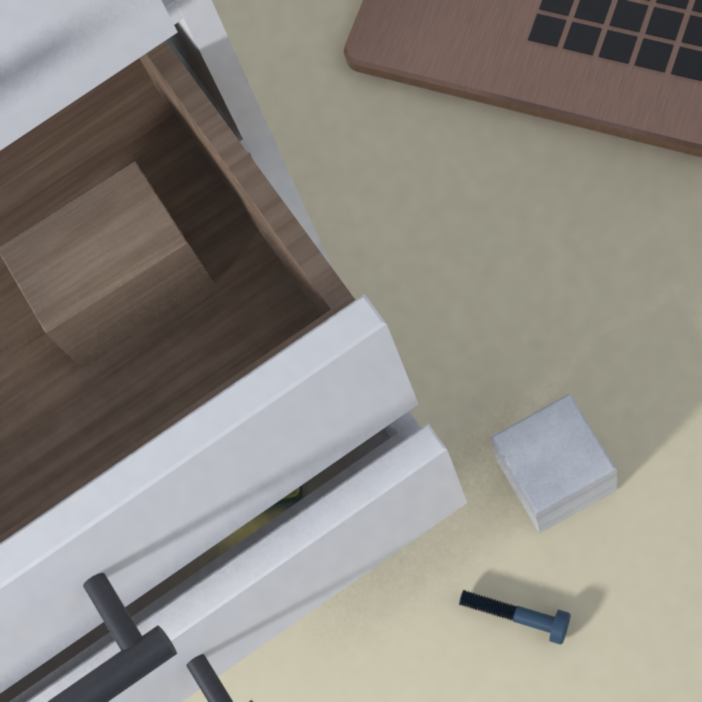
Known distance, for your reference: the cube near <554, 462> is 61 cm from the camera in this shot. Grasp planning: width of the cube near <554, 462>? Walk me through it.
Depth: about 61.0 cm (as stated)
Endpoints: (512, 486), (598, 438)
Size in pixels = sqrt((598 - 512)^2 + (486 - 438)^2) = 98 px
Focal length: about 1520 px
True size = depth * size in pixels / focal length = 61.0 * 98 / 1520 = 3.9 cm
